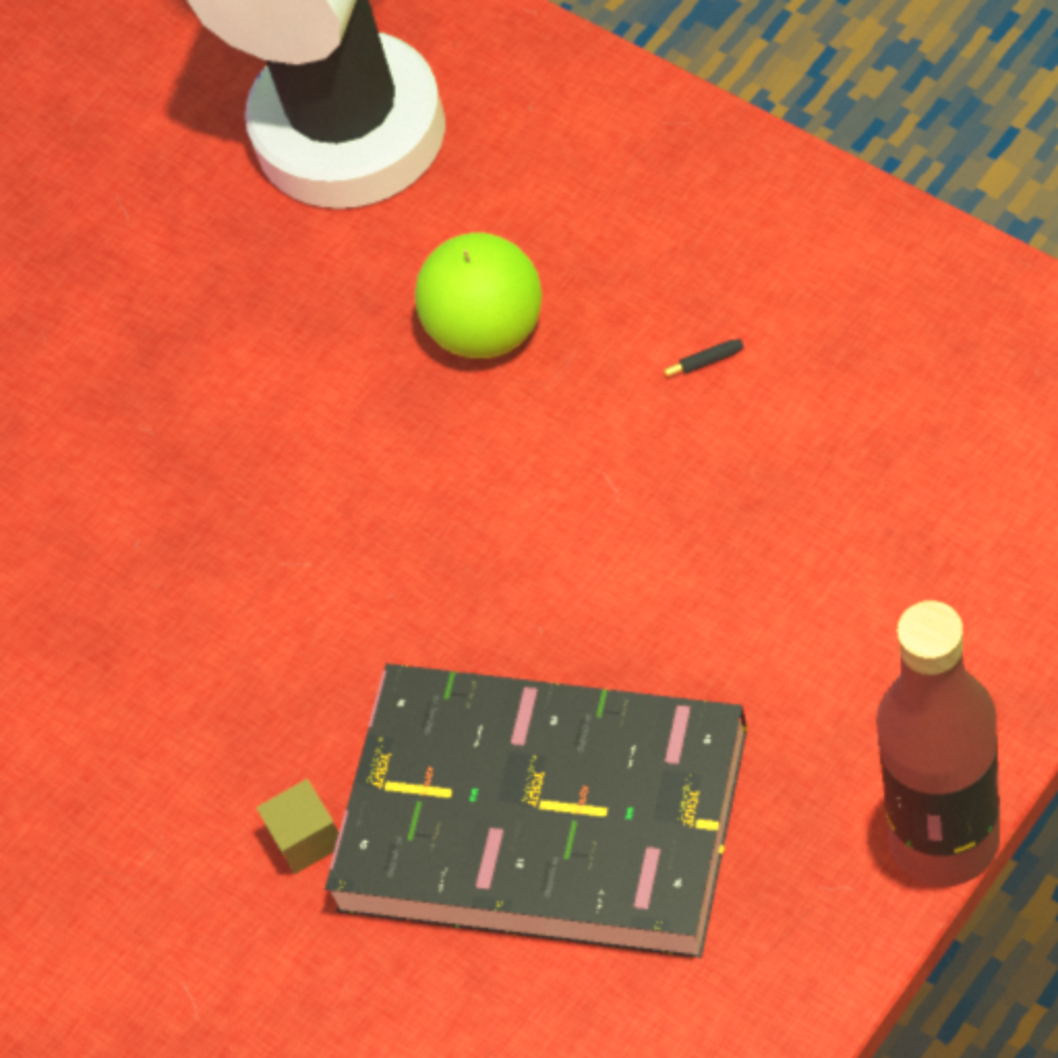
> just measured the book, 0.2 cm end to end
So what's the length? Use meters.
About 0.2 m, going by the photo. Is 0.2 cm a typo?
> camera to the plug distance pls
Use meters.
1.7 m
